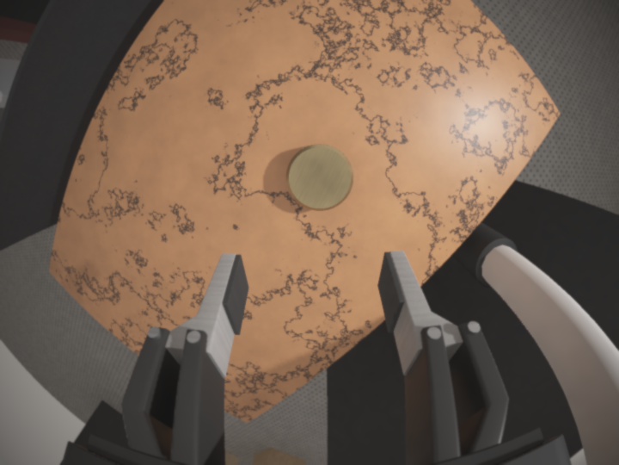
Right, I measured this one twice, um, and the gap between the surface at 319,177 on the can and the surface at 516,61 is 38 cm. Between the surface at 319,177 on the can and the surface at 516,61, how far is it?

38 cm

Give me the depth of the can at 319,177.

34 cm

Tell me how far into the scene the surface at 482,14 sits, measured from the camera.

27.6 cm

